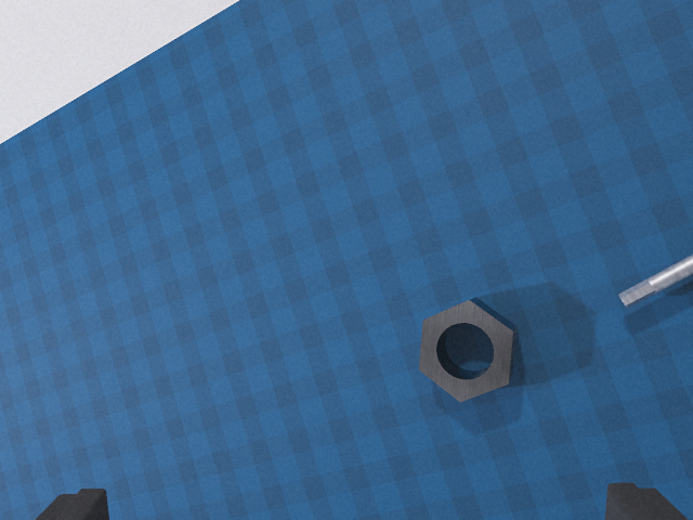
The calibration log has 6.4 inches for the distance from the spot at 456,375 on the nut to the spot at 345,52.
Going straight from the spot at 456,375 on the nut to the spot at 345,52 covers 6.4 inches.
